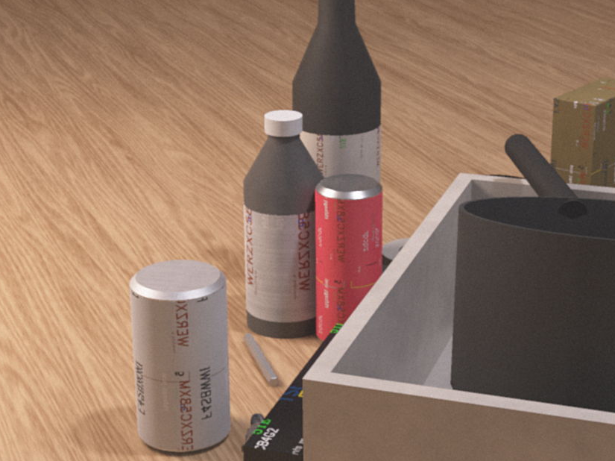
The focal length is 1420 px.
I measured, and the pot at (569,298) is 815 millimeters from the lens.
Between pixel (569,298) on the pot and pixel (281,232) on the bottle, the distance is 365 millimeters.
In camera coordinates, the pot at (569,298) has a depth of 815 millimeters.
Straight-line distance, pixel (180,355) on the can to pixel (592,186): 387 millimeters.
